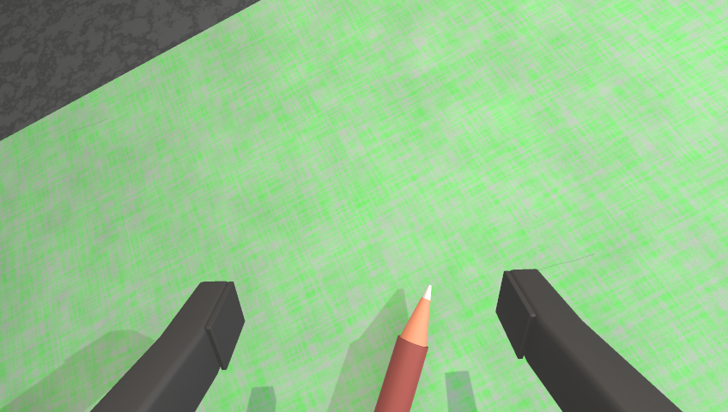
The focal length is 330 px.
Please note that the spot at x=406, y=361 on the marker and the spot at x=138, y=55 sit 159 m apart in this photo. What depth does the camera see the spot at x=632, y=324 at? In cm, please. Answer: 18.2 cm
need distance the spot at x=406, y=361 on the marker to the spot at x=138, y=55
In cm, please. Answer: It looks closer to 159 cm, so I'd double-check that 159 m.
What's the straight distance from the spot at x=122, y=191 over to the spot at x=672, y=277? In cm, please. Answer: 36.8 cm
